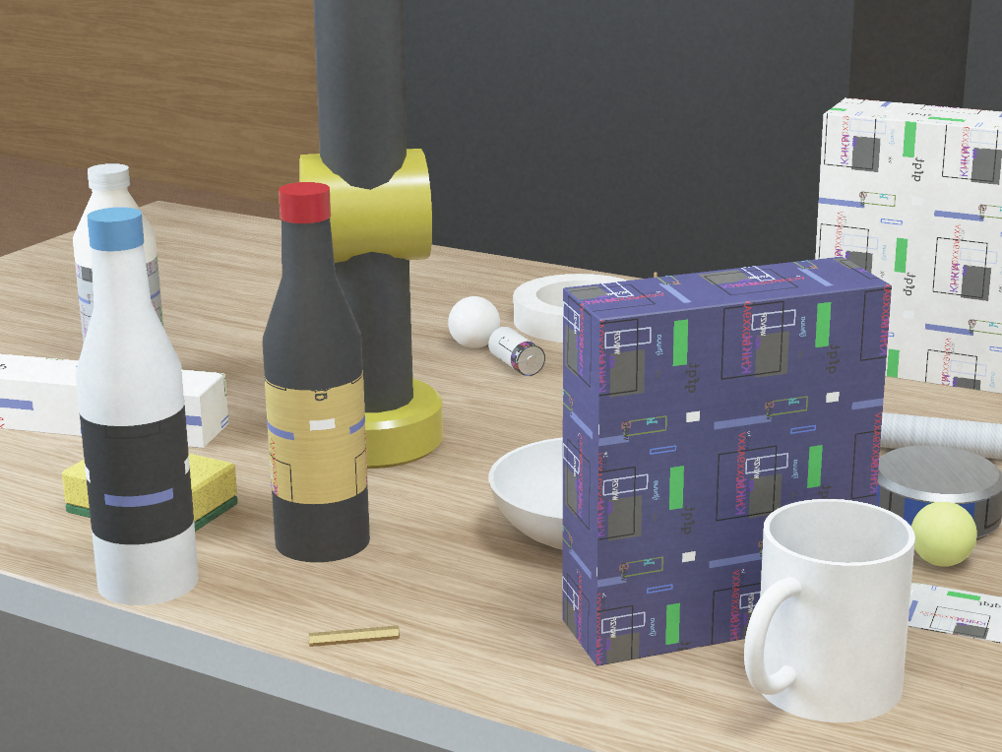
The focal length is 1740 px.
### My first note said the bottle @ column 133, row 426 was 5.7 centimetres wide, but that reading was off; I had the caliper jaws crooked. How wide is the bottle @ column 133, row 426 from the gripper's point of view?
about 5.8 centimetres

